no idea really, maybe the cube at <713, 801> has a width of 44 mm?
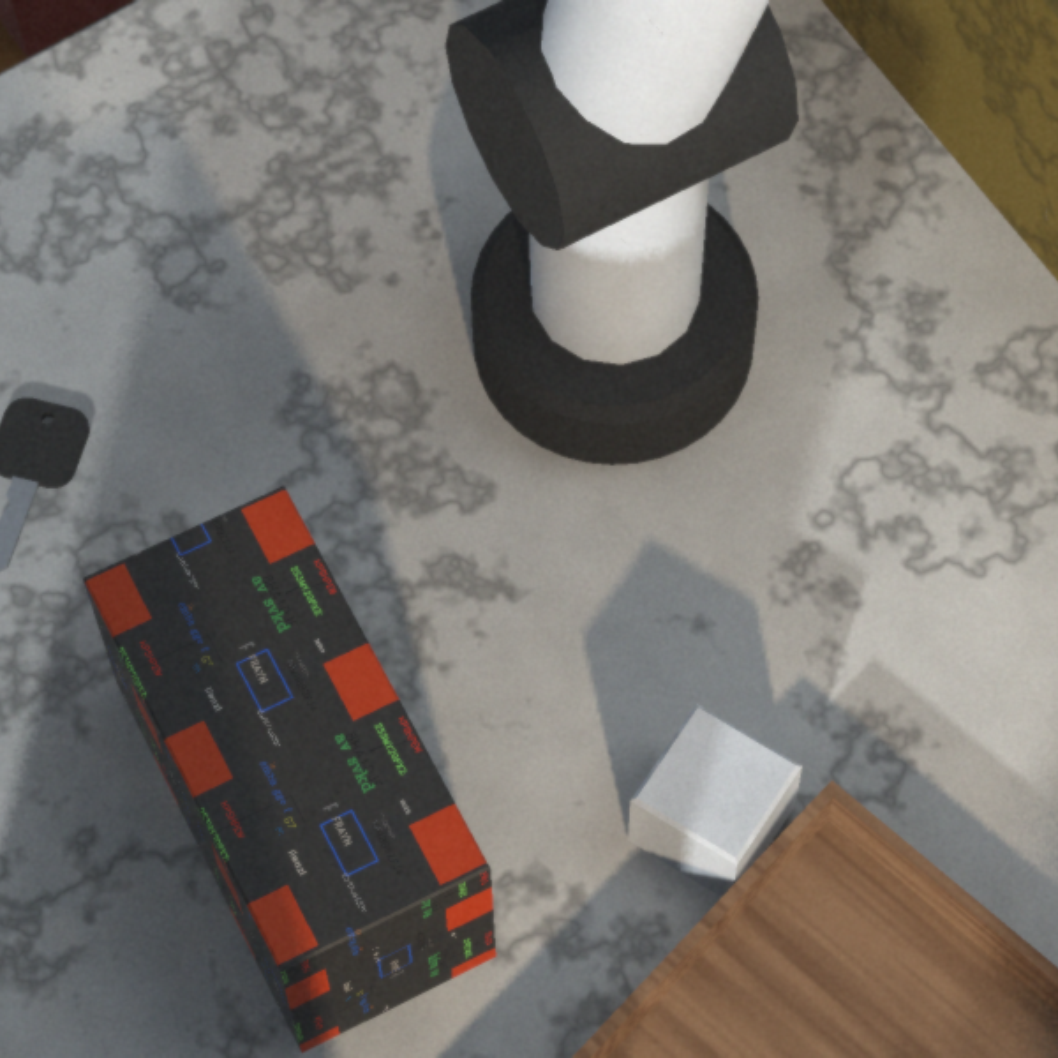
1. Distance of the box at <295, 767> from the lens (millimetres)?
855 mm.
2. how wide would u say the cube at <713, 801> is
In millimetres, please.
40 mm.
